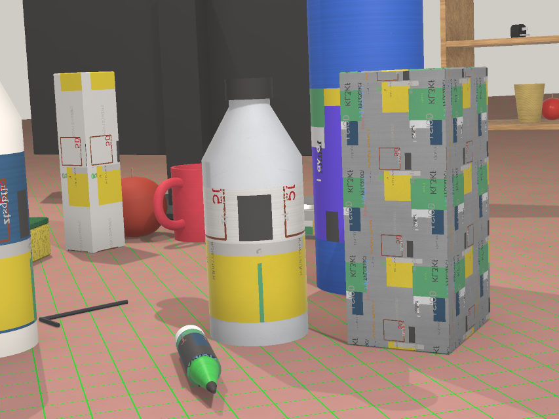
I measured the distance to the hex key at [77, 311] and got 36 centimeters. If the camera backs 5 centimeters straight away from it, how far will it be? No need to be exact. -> 41 centimeters.
